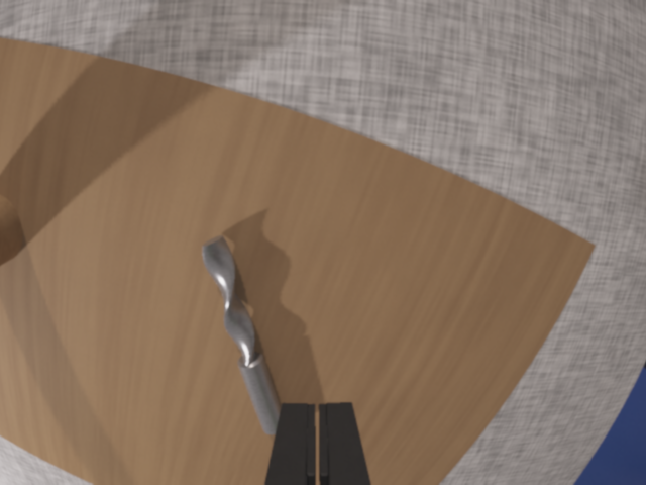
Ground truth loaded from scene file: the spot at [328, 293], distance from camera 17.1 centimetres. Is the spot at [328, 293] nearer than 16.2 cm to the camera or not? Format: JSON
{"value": false}
